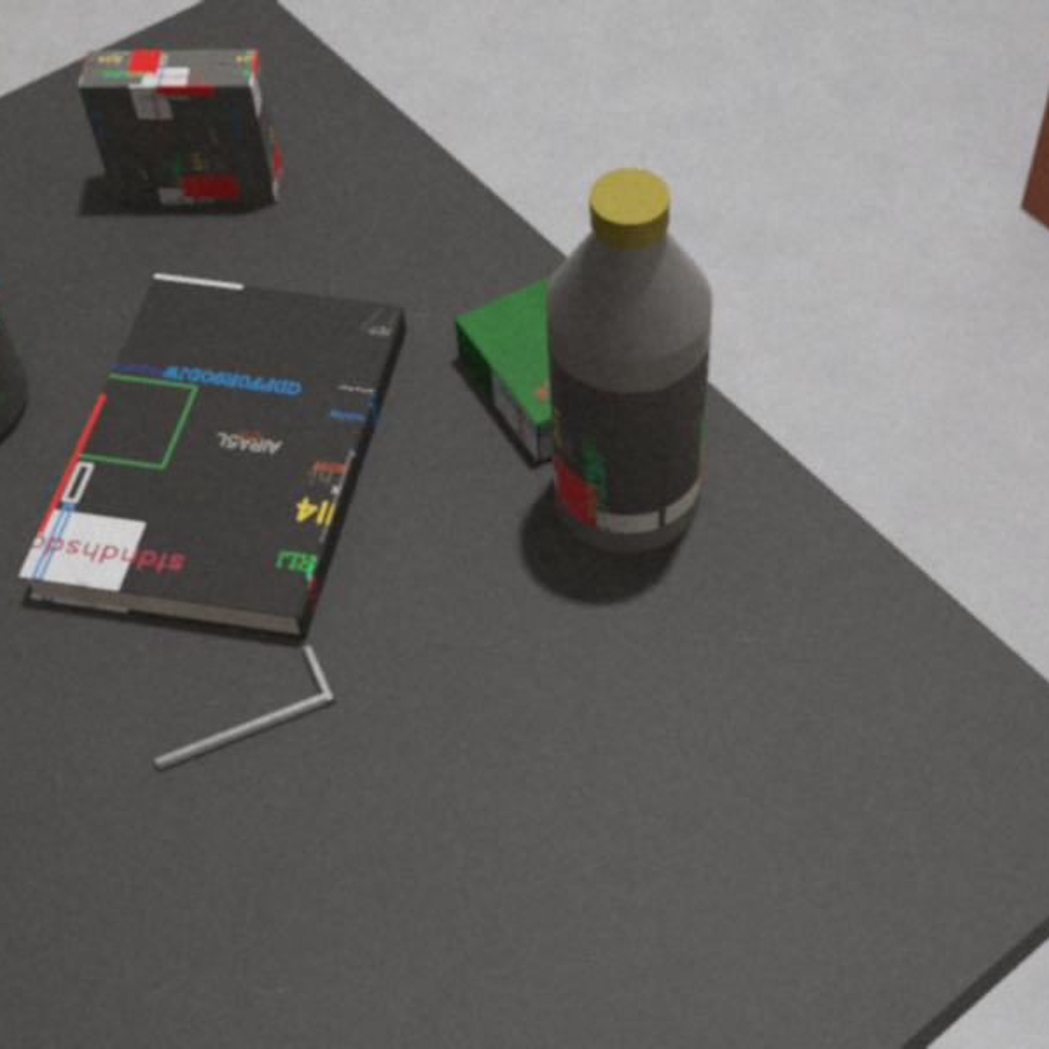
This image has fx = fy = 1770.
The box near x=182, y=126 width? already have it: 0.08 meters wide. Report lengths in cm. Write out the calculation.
Physical size = 8.0 cm (as stated)
There's nothing to calculate: the width is 8.0 cm.
